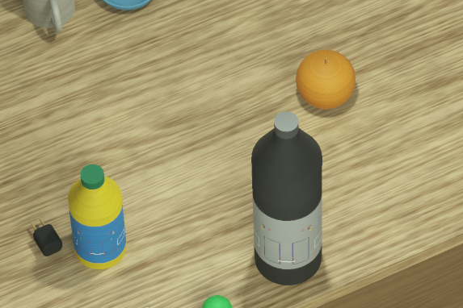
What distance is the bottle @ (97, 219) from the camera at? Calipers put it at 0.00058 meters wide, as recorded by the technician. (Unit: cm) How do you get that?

0.00058 meters can't be right, so I'll go by the picture.
Real size ≈ 6.7 cm
Edges: (70, 219), (123, 213)
Apparent size = √((123 - 70)² + (219 - 213)²) = 53 px
Focal length ≈ 2930 px
Distance = focal length · real size / apparent size = 2930 · 6.7 / 53 = 370.4 cm
